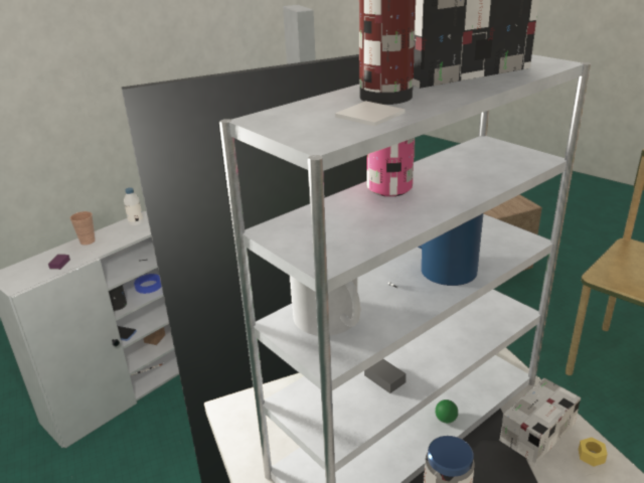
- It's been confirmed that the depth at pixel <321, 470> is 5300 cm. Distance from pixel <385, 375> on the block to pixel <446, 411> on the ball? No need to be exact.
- Looks like 18 cm.
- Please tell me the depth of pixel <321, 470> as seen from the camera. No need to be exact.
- 5300 cm can't be right. It looks like about 97 cm.
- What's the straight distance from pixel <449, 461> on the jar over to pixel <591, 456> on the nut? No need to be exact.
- They're about 30 cm apart.
